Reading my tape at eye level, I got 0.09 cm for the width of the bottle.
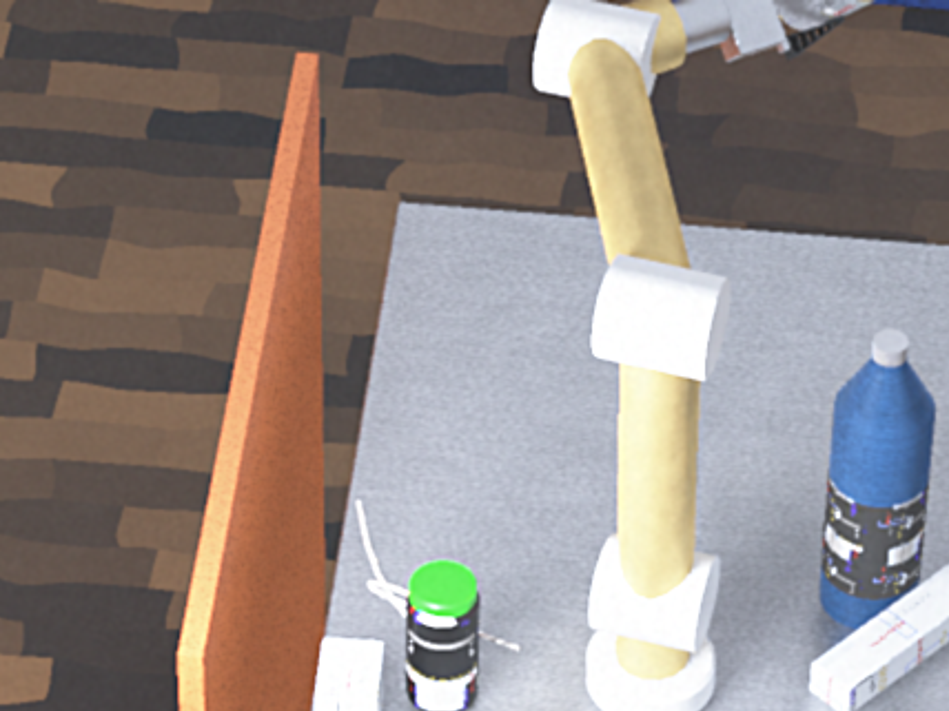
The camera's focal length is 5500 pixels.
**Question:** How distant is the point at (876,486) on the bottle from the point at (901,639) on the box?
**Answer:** ~0.15 metres

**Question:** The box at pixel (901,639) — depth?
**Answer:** ~4.8 metres

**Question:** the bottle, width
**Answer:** I think there's been a mix-up: it looks like 0.09 metres, not 0.09 cm.

